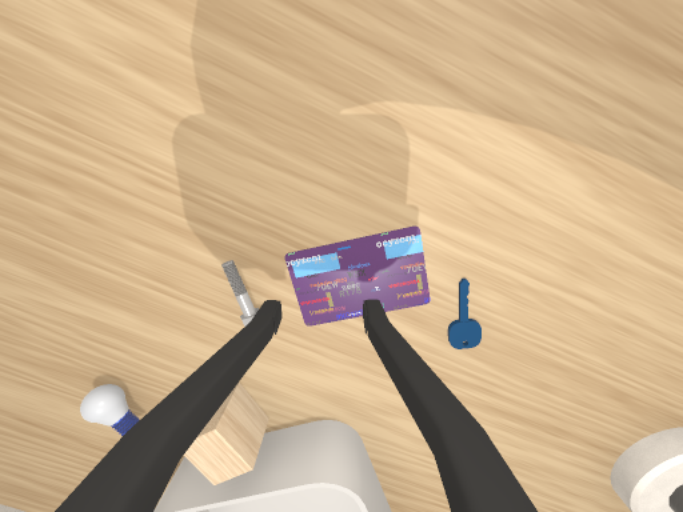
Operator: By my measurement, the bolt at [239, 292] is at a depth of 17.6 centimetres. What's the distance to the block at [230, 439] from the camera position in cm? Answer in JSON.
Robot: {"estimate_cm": 17.7}
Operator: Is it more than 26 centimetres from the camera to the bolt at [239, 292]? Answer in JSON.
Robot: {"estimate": false}
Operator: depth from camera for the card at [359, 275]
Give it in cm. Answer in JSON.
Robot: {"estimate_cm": 17.9}
